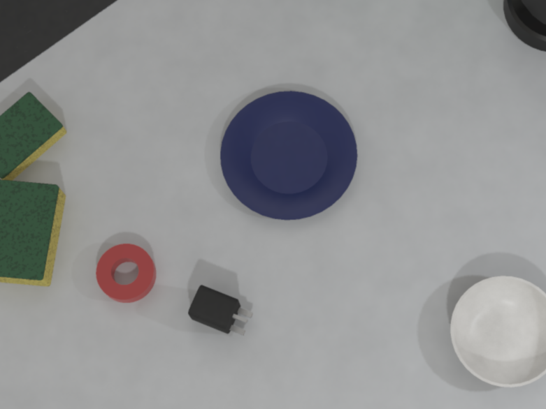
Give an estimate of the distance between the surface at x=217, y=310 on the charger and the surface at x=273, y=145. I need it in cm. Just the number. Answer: 22.3
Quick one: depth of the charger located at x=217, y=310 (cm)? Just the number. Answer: 115.2
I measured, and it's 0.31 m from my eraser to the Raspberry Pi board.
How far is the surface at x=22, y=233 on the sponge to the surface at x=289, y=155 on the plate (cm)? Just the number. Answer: 32.4
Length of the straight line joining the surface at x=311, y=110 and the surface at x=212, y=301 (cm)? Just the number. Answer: 26.9
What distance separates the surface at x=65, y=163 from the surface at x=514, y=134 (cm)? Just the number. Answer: 54.7
